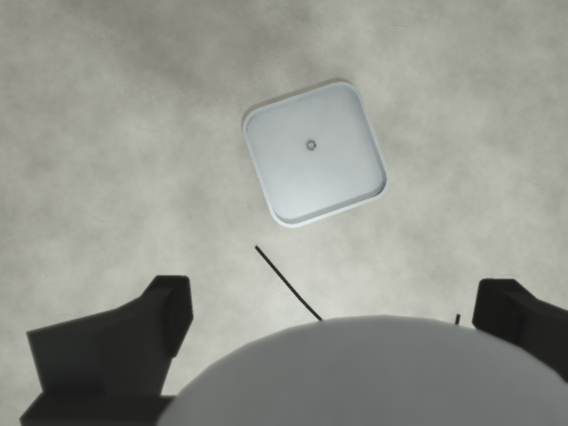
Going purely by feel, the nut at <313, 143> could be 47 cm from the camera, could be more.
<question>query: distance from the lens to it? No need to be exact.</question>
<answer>37 cm</answer>
